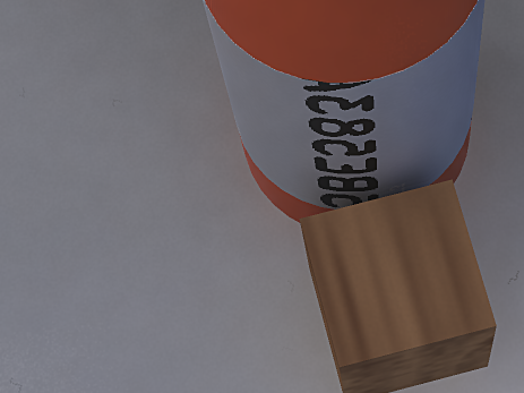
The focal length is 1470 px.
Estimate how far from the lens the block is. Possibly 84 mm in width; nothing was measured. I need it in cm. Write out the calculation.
Physical size ≈ 2.9 cm
Edge pixels: (322, 311), (479, 269)
Apparent size = √((479 - 322)² + (311 - 269)²) = 163 px
Distance from the camera = focal length · physical size / apparent size = 1470 · 2.9 / 163 = 26.2 cm
